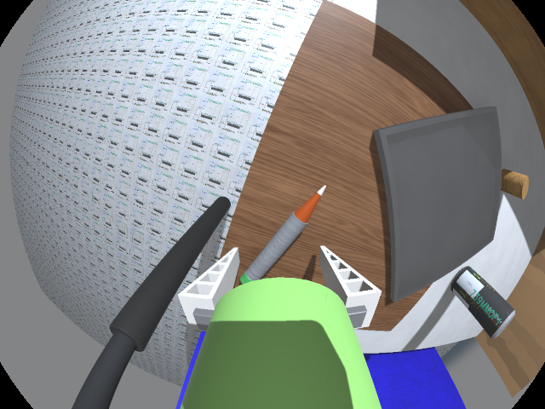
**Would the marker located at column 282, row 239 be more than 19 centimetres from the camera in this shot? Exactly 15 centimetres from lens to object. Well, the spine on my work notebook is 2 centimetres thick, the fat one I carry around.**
no

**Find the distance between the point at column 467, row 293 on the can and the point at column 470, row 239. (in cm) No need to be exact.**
8 centimetres

